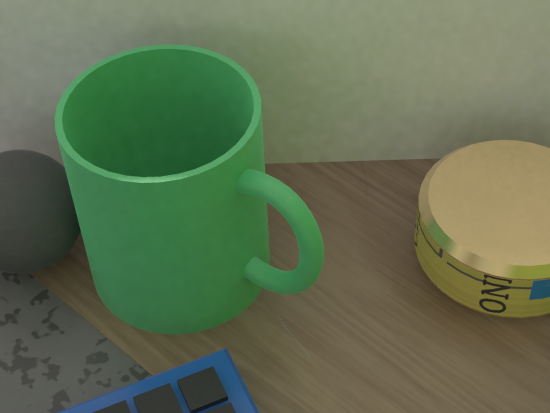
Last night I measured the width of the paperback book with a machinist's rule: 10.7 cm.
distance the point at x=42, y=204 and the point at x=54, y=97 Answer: 7 cm
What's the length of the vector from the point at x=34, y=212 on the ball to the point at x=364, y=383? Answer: 16 cm
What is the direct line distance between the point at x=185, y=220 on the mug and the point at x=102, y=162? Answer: 8 cm
